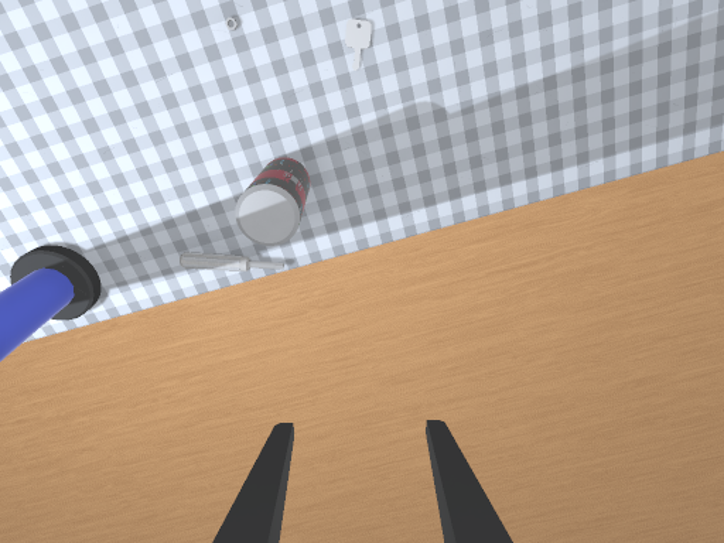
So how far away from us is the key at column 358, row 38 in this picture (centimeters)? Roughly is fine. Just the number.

41

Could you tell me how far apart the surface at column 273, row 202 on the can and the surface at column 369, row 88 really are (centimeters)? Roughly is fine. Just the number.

18

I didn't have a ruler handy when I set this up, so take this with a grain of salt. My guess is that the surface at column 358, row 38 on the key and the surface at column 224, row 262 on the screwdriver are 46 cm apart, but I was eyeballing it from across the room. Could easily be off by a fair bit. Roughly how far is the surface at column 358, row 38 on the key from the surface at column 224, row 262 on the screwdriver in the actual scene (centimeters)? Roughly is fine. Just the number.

27

